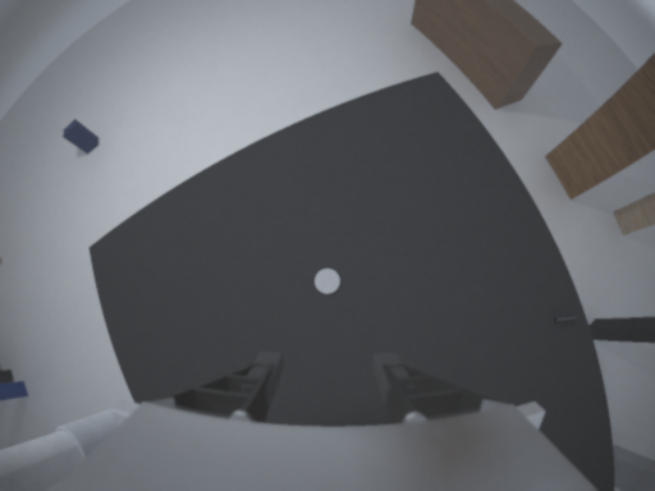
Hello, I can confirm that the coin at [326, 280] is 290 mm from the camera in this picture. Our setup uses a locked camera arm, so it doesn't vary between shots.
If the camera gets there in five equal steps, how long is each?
58 mm
